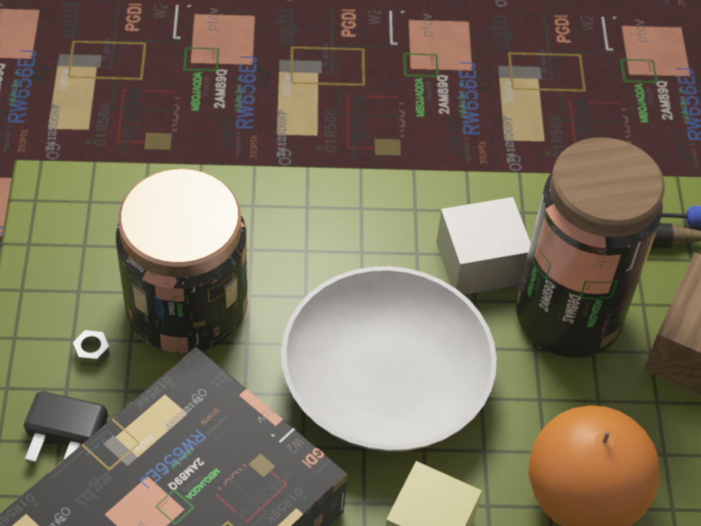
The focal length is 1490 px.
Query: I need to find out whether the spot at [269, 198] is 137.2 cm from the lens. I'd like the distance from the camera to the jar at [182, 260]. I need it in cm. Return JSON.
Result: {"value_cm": 85.5}
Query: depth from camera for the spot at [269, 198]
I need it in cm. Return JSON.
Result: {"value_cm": 100.7}
